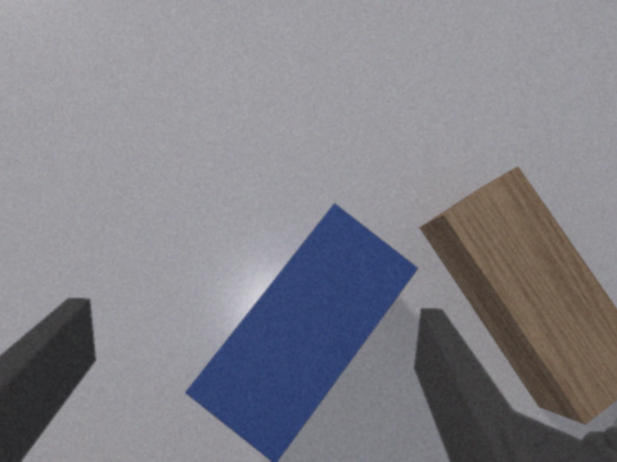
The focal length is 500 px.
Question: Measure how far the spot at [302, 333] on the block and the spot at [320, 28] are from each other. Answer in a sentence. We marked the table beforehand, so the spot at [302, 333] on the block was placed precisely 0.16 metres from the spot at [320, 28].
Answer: I get 0.16 metres.

